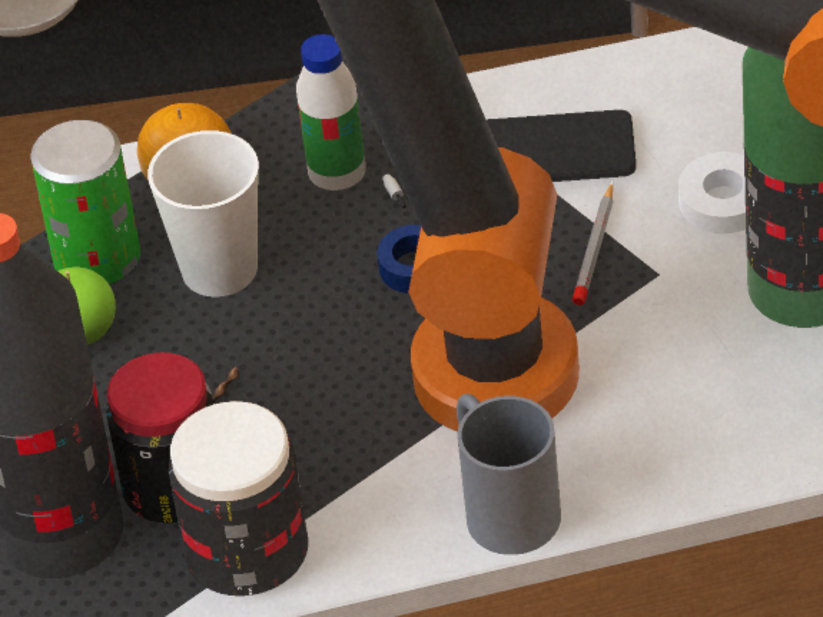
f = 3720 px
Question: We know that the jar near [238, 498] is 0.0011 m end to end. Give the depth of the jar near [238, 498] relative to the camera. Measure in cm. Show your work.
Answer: 0.0011 m can't be right, so I'll go by the picture.
Actual span ≈ 13.7 cm
Endpoints: (220, 404), (256, 593)
Span in the image = √((256 - 220)² + (593 - 404)²) = 192 px
Depth = focal length × actual span / span in the image = 3720 × 13.7 / 192 = 265.4 cm
